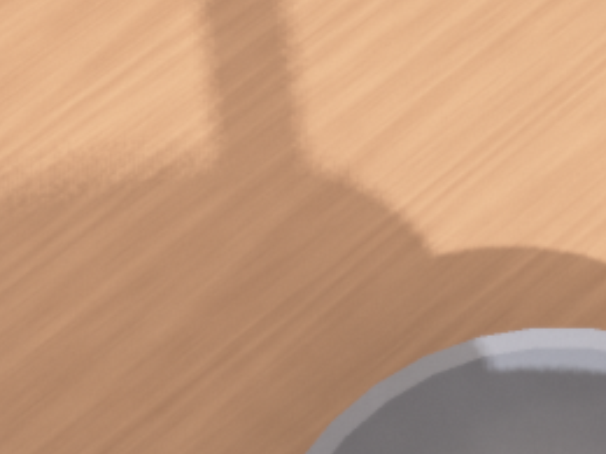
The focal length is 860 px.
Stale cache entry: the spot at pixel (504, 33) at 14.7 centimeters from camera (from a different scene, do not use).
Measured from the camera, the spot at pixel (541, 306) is 16.3 centimeters away.
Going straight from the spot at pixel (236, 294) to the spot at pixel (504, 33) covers 7.7 centimeters.
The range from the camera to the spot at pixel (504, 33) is 17.7 centimeters.
